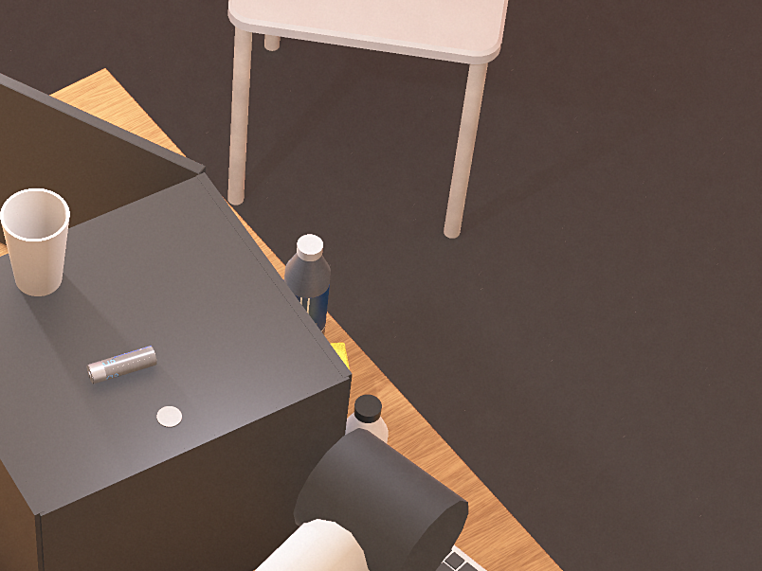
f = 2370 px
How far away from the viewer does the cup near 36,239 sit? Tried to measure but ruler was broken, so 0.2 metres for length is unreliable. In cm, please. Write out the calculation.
Real size ≈ 11.5 cm
Endpoints: (34, 188), (34, 295)
Size in pixels = 295 - 188 = 107 px
Depth = focal length * real size / size in pixels = 2370 * 11.5 / 107 = 254.7 cm
